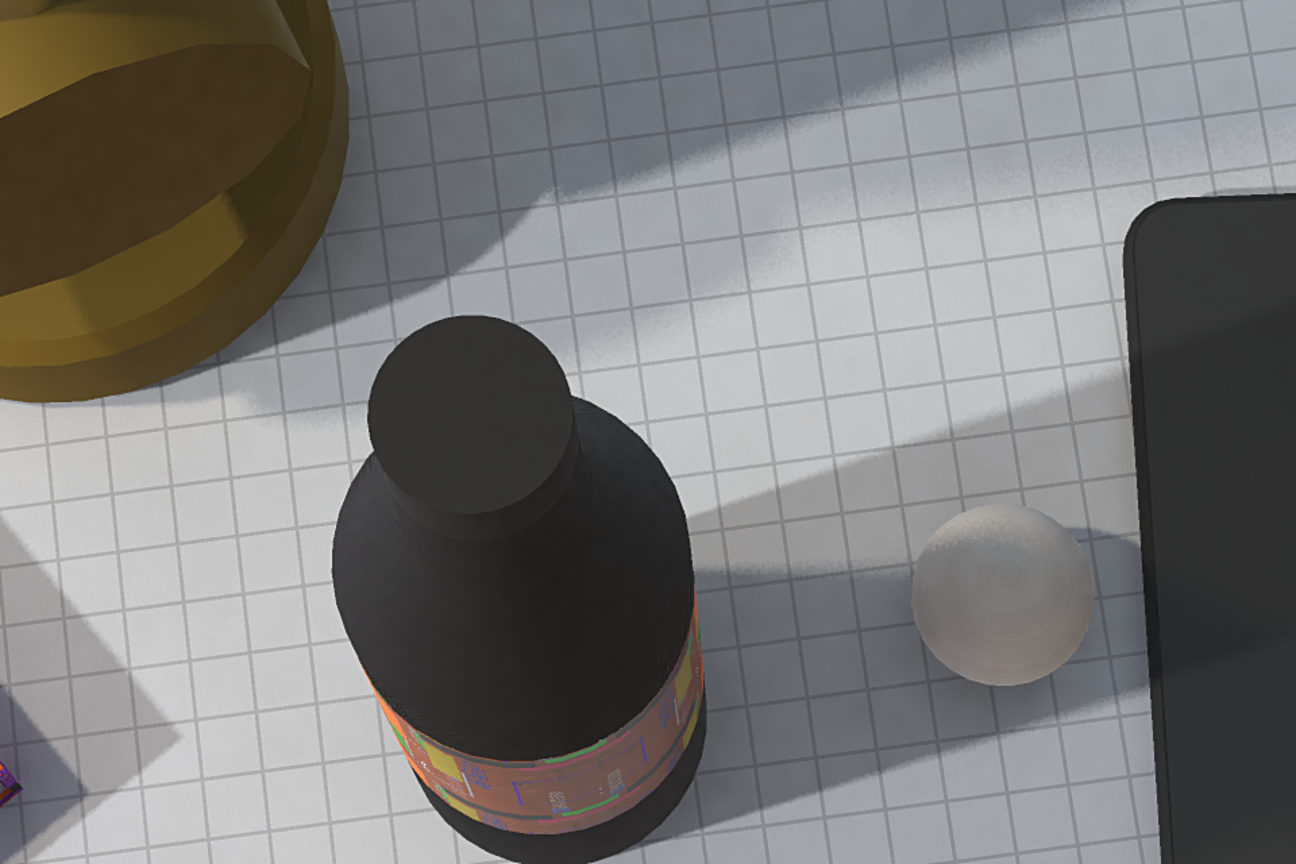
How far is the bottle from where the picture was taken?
approximately 668 mm

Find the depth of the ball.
approximately 810 mm

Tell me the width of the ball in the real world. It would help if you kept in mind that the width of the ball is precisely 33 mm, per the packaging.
33 mm

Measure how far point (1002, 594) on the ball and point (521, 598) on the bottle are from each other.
approximately 158 mm

